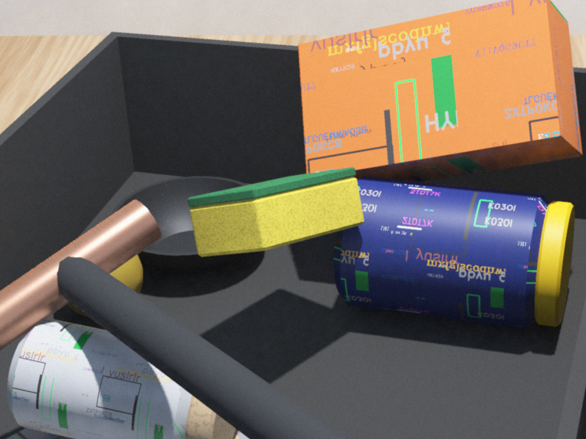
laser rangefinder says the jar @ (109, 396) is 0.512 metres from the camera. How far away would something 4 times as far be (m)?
2.048 metres.
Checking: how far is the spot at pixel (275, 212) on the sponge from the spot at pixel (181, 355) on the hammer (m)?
0.12 metres.
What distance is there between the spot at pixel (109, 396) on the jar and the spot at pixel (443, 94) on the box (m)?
0.218 metres.
